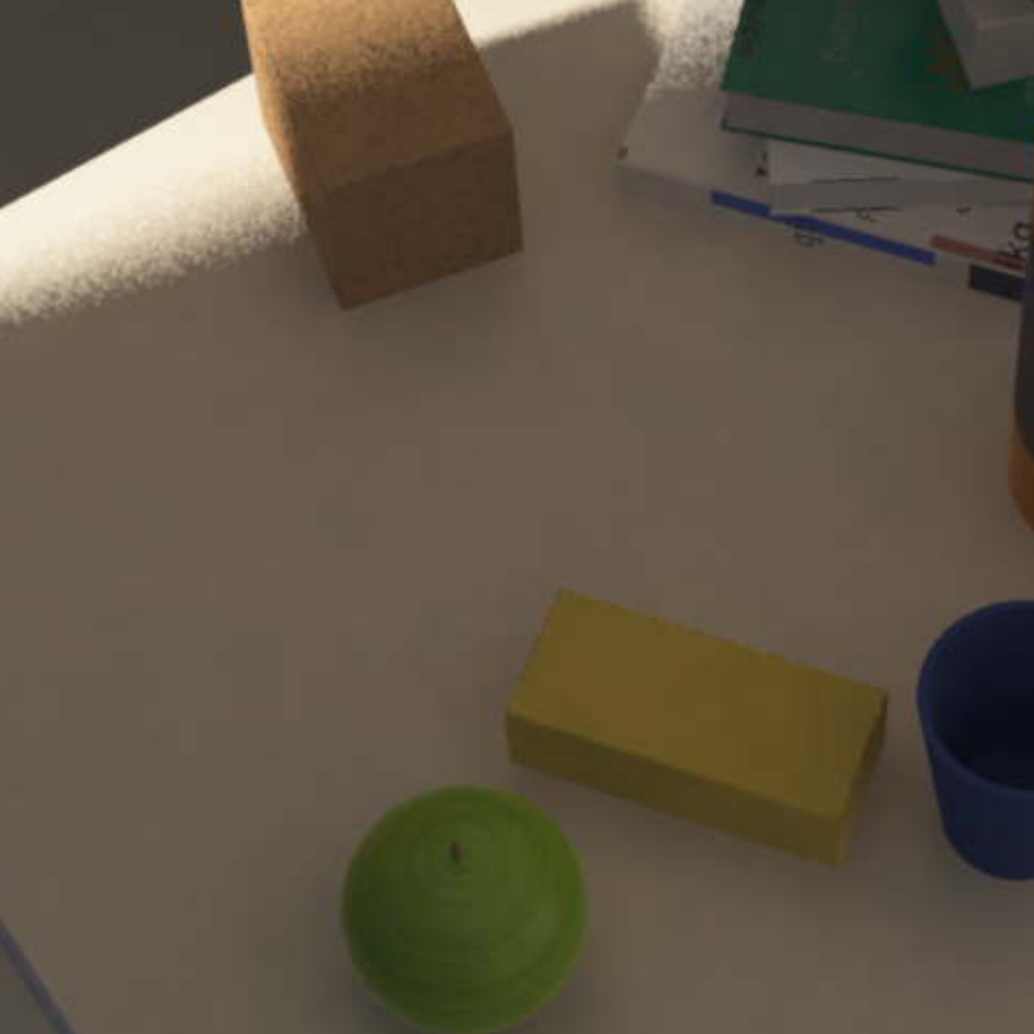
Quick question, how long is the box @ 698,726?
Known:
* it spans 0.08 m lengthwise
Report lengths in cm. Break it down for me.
Actual size = 8.0 cm (from the question)
No estimate is needed, so the answer is 8.0 cm.
